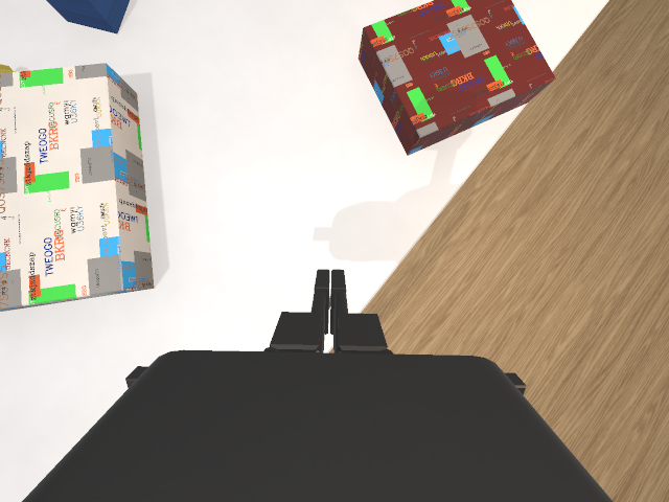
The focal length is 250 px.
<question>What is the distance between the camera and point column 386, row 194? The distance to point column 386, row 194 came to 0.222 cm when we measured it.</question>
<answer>0.222 cm can't be right. It looks like about 0.222 metres.</answer>
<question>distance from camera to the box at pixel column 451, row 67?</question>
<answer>approximately 0.203 metres</answer>
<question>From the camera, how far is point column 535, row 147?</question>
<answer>approximately 0.954 metres</answer>
